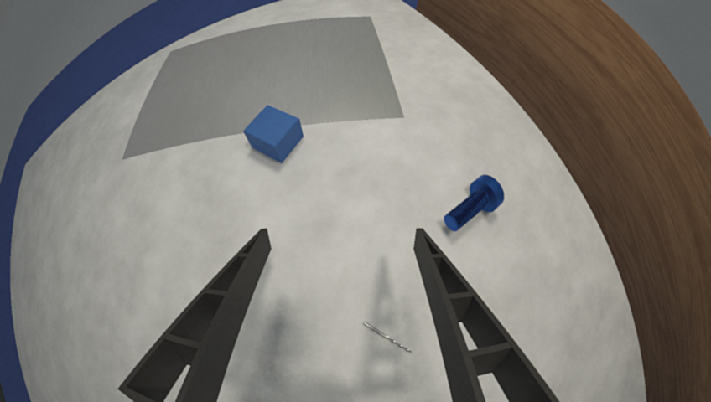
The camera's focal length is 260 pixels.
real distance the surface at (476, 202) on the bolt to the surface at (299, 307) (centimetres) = 19
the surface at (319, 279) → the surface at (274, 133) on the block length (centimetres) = 15
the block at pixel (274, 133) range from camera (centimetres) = 25
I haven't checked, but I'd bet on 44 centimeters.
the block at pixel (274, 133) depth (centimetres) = 25
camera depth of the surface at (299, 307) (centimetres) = 22
